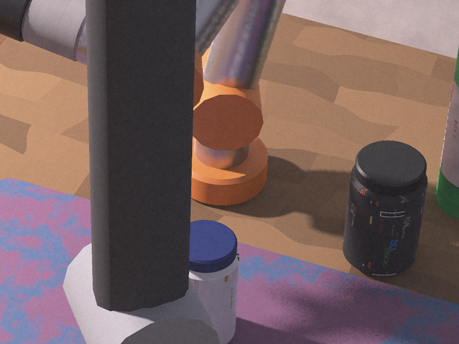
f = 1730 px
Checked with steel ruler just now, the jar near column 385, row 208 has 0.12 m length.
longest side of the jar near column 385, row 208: 0.12 m
